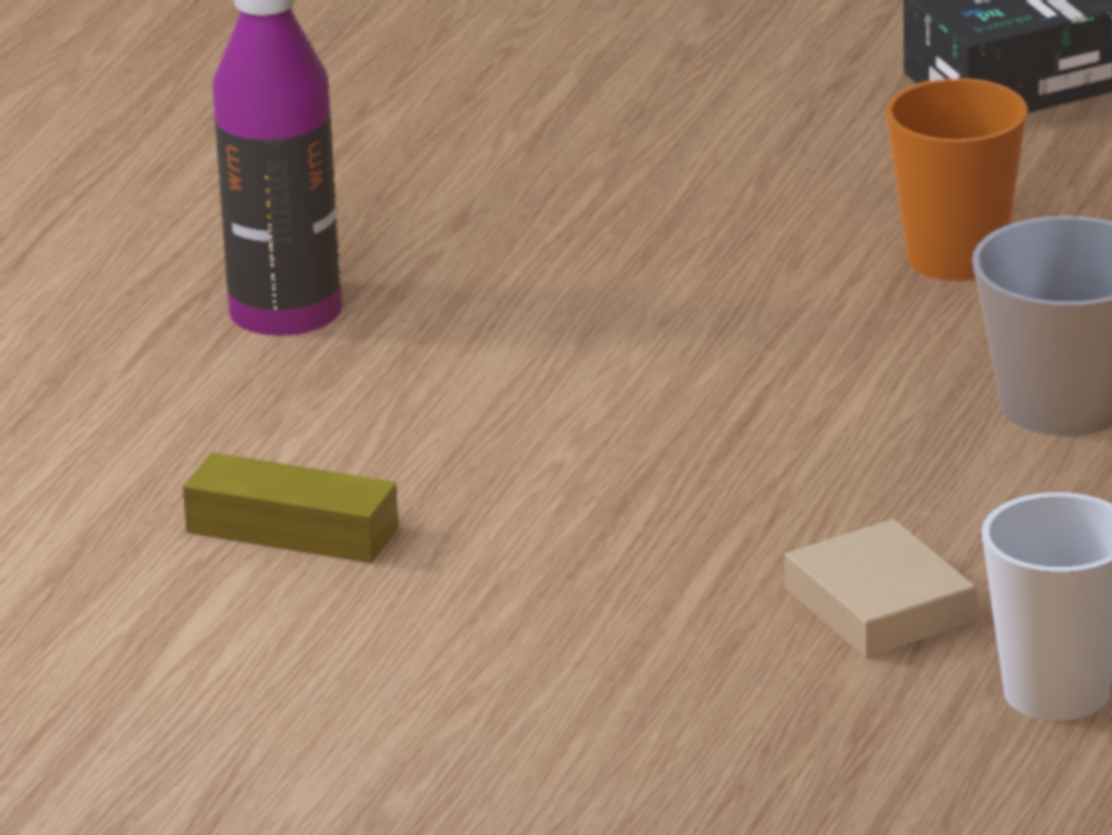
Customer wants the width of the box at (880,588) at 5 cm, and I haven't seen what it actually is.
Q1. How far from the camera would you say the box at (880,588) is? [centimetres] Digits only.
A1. 272

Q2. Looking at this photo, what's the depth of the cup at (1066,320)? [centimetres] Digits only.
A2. 283

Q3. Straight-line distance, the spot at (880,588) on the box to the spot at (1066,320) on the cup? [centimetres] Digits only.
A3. 19

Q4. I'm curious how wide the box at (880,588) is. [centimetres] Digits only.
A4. 7

